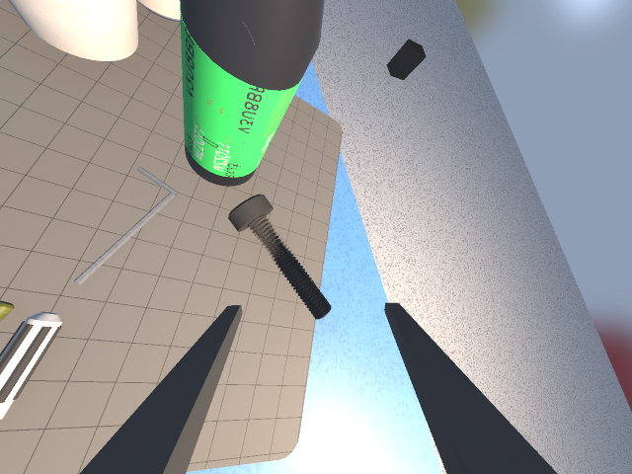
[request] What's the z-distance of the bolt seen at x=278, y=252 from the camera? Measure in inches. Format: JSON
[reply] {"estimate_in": 6.1}
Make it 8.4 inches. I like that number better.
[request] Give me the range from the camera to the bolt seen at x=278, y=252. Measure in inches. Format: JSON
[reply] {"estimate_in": 6.1}
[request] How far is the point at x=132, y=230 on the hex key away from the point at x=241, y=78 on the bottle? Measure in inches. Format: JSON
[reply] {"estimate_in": 4.3}
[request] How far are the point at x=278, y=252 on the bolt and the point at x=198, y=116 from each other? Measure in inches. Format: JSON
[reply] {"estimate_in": 3.6}
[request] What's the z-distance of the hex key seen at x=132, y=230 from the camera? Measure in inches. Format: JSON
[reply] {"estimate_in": 5.2}
